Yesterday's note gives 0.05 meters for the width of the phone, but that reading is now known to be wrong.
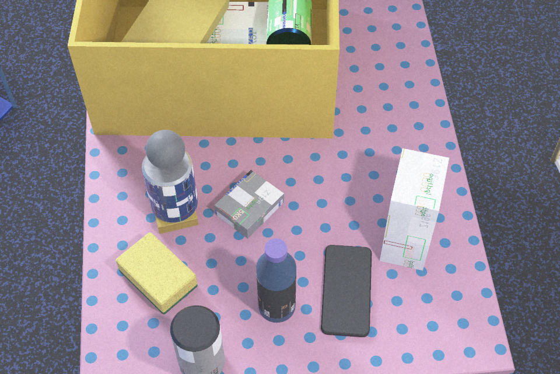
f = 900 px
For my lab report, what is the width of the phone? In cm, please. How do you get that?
Depth ≈ 134.1 cm
Edge pixels: (323, 289), (370, 292)
Size in pixels = √((370 - 323)² + (292 - 289)²) = 47 px
Actual size = depth × size in pixels / focal length = 134.1 × 47 / 900 = 7.0 cm
